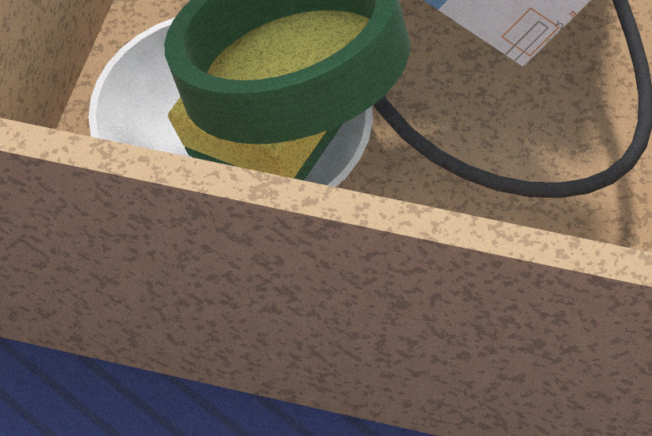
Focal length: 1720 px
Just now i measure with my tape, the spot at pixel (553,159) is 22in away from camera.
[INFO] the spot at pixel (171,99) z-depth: 22.1in
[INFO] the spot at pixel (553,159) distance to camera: 22in
